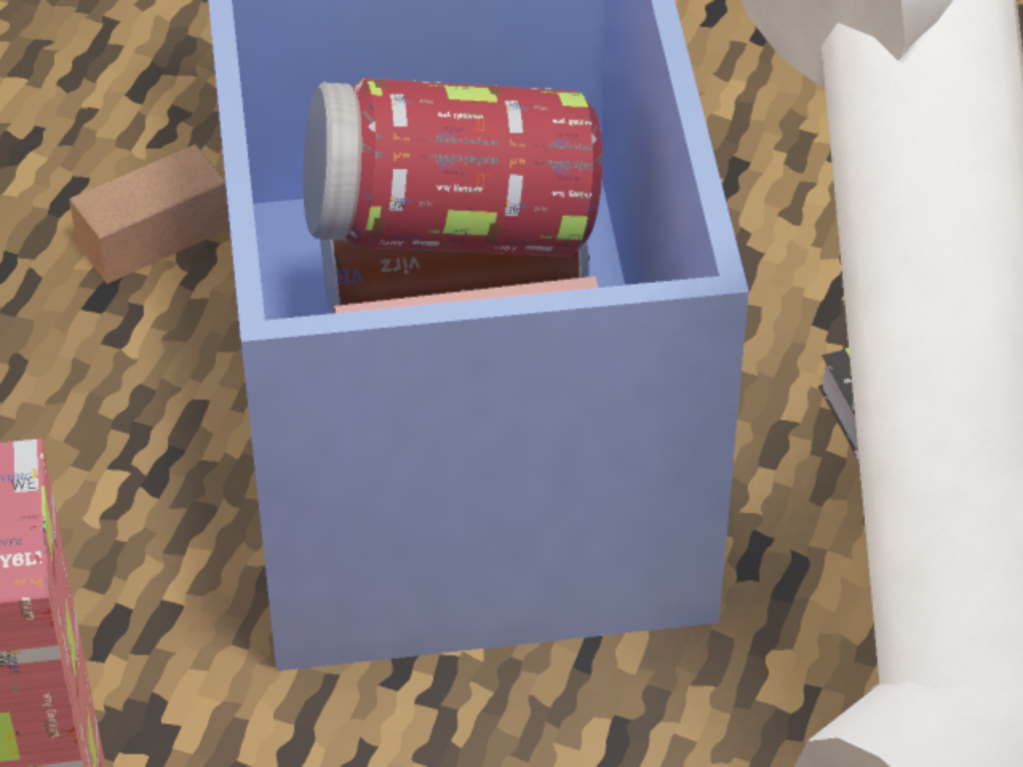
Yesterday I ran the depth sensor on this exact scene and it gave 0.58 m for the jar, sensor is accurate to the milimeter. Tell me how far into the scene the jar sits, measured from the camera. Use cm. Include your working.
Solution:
Depth ~ 58.0 cm (your figure)
Answer: 58.0 cm
